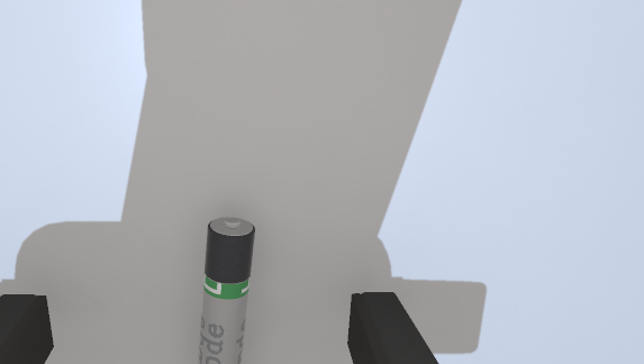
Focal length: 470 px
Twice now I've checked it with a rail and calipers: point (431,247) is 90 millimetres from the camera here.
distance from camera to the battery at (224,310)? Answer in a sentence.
Along the camera's viewing axis, the battery at (224,310) is 78 millimetres out.
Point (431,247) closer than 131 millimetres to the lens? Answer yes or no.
Yes
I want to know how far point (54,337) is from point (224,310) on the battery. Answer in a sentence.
Going straight from point (224,310) on the battery to point (54,337) covers 35 millimetres.
